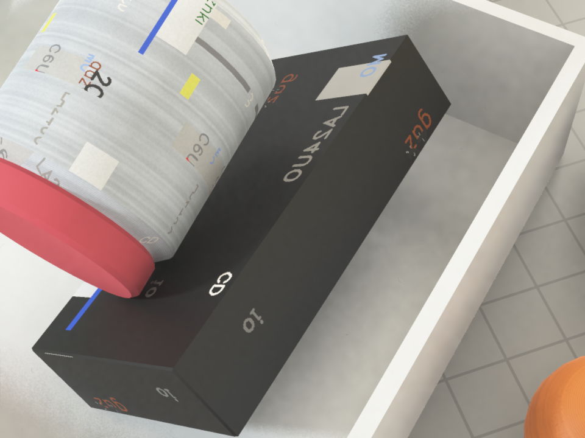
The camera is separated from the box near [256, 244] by 38 centimetres.
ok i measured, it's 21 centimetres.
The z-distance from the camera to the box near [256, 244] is 21 centimetres.
